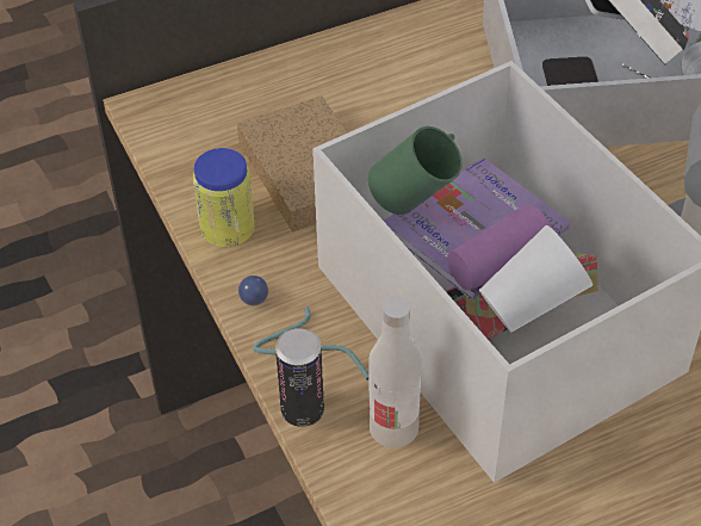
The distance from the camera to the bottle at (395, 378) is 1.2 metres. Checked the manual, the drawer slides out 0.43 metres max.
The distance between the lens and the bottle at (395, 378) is 1.2 metres.
